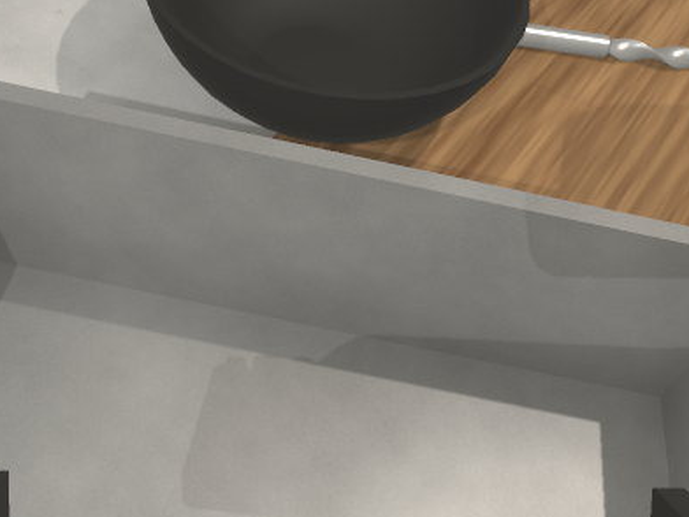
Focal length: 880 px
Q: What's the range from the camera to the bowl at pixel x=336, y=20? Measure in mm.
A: 382mm
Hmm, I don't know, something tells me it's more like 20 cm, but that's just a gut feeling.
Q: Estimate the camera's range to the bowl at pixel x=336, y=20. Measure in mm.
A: 382mm
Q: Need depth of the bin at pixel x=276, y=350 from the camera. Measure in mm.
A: 278mm
